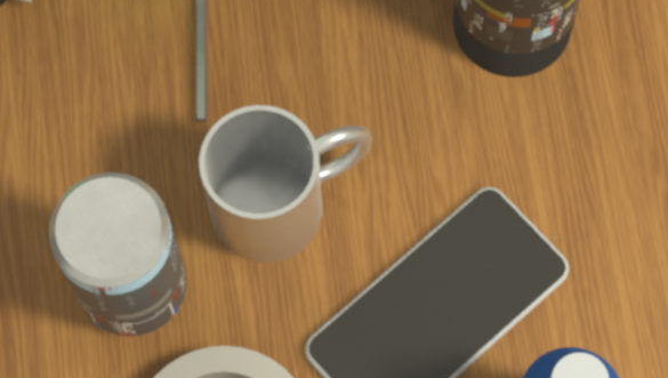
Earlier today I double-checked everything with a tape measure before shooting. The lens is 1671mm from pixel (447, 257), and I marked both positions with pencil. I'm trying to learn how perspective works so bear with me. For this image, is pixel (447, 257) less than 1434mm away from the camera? No
